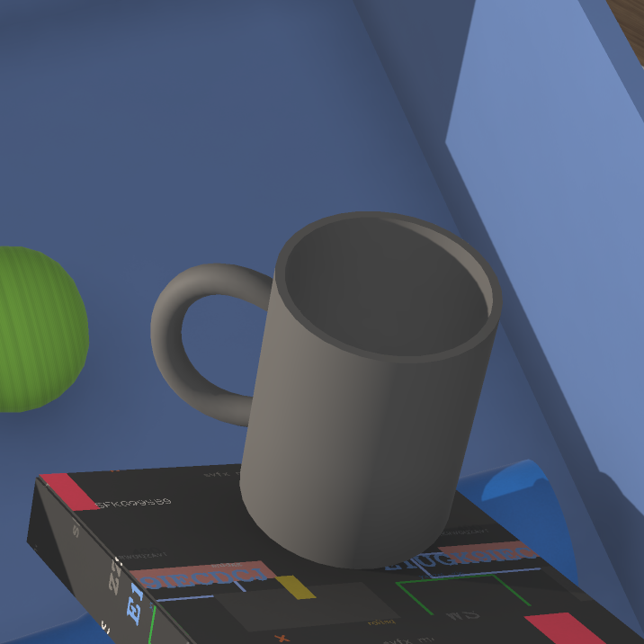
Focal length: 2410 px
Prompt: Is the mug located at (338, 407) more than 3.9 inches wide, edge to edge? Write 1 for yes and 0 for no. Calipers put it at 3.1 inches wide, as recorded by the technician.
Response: 0

